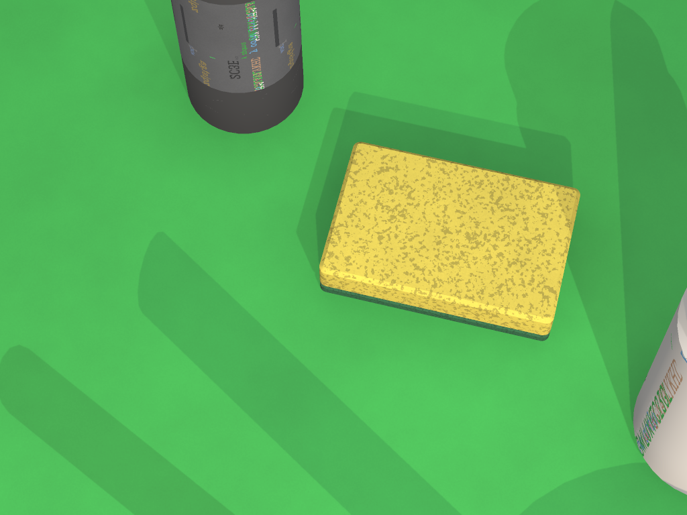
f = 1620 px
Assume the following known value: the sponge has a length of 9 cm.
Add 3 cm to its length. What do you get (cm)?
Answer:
12 cm
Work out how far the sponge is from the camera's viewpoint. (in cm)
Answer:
61.7 cm
